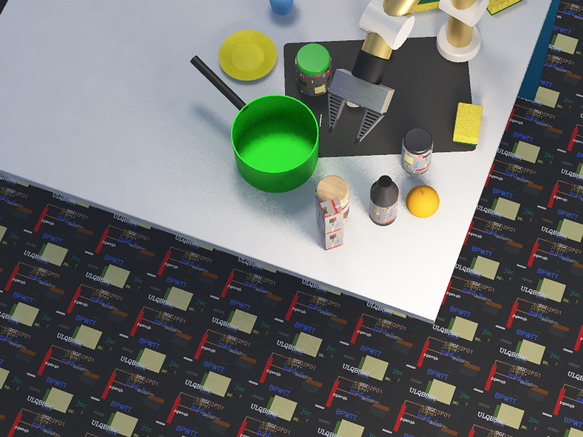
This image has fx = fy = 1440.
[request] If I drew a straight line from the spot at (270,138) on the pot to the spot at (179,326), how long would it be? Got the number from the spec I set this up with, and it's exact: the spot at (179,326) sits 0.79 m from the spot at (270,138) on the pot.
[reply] It's 0.79 m, as stated.
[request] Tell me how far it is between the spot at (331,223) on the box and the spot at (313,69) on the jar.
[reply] Straight line: 0.4 m.
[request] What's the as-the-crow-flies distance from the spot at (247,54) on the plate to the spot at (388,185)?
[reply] It comes to 0.57 m.
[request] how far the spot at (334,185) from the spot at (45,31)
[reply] It comes to 0.87 m.
